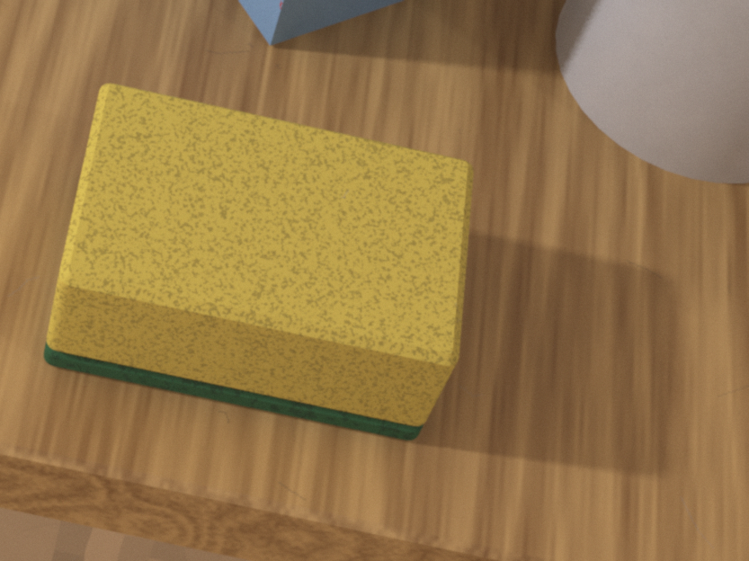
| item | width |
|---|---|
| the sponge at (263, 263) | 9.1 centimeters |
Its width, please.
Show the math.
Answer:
Actual size: about 9.1 cm (your figure)
So the width is 9.1 cm.
